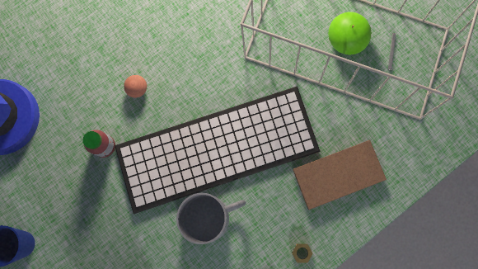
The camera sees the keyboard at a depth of 114.1 cm.
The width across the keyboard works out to 12.8 cm.
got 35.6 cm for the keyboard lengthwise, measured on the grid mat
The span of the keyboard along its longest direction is 35.6 cm.
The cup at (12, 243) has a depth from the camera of 111.4 cm.
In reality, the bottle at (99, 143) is 4.1 cm wide.
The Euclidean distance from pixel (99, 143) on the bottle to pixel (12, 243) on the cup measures 25 cm.
